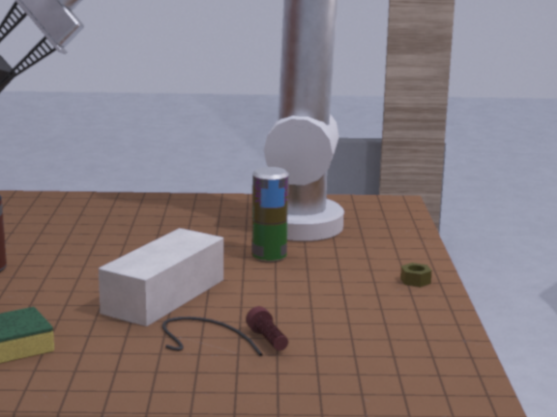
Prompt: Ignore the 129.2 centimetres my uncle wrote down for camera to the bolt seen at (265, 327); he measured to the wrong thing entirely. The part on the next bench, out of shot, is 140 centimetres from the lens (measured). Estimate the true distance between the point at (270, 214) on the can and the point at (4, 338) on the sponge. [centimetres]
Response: 44.9 centimetres

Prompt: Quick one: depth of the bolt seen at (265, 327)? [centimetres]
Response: 120.7 centimetres

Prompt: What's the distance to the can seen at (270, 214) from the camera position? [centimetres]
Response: 144.3 centimetres

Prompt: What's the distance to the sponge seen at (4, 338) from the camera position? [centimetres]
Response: 114.4 centimetres

